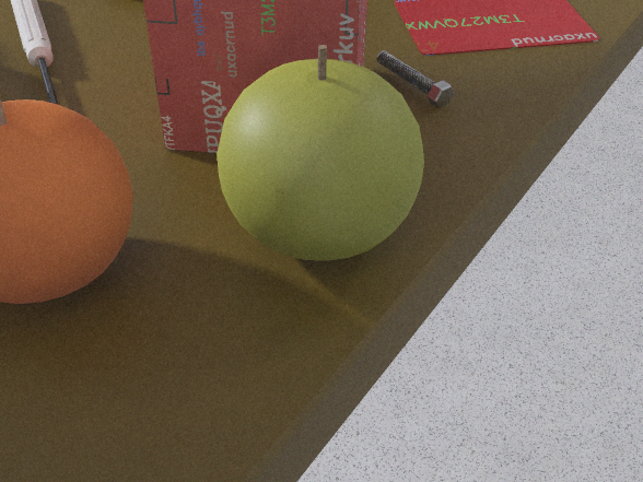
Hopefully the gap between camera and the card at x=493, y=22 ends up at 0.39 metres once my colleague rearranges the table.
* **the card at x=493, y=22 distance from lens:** 0.374 metres.
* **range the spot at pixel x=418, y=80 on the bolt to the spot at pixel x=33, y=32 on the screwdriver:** 0.169 metres.
